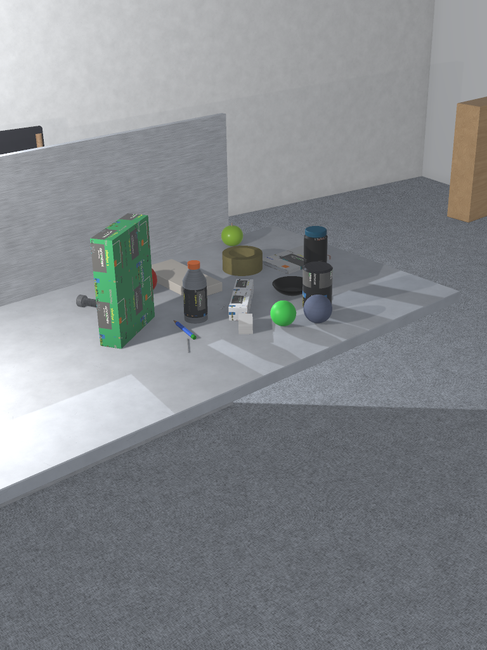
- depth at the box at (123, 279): 1.9 meters
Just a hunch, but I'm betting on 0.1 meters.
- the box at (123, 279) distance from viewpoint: 1.9 meters
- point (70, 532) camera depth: 2.6 meters
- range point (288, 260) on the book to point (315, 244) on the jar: 0.2 meters
